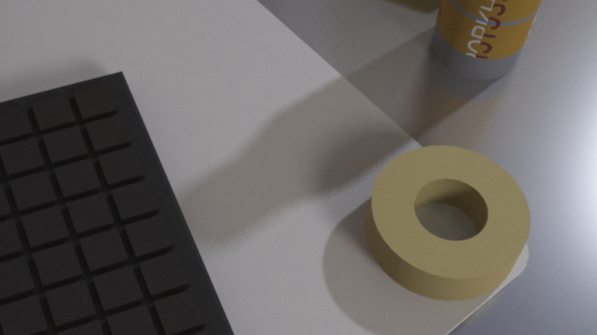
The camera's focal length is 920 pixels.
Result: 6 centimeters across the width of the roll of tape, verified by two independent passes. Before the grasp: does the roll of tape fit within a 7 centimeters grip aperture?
Yes

